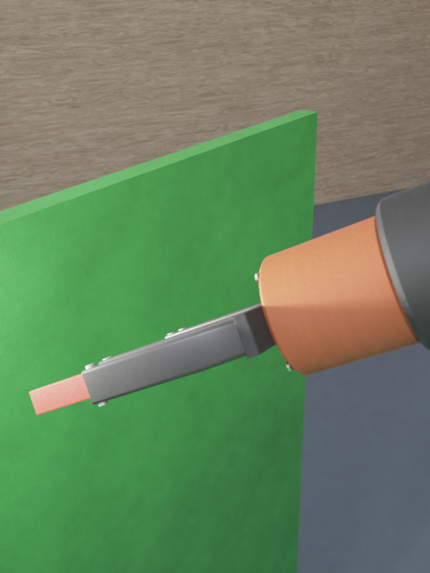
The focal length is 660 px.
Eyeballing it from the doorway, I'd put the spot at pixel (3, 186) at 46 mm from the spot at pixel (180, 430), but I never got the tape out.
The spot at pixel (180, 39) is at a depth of 3165 mm.
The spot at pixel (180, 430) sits 626 mm from the camera.
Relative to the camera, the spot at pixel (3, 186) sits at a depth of 3089 mm.
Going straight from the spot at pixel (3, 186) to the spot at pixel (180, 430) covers 2708 mm.
